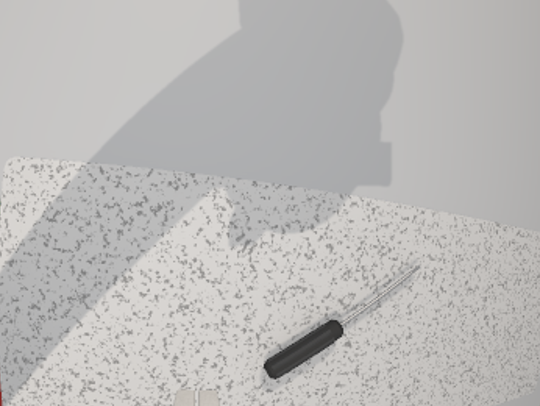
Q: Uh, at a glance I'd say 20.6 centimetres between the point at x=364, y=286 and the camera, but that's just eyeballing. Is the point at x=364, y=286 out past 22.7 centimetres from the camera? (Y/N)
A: Y.
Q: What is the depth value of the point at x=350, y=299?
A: 27.1 centimetres.
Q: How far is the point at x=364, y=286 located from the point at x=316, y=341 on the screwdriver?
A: 6 centimetres.
